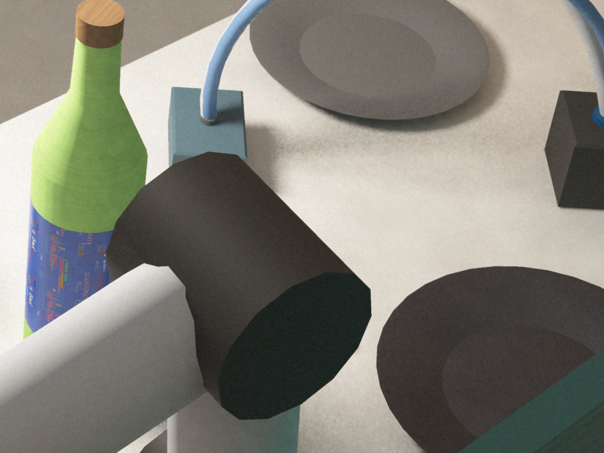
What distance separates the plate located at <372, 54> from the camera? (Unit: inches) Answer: approximately 69.5 inches
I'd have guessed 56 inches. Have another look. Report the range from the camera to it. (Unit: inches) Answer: approximately 69.5 inches
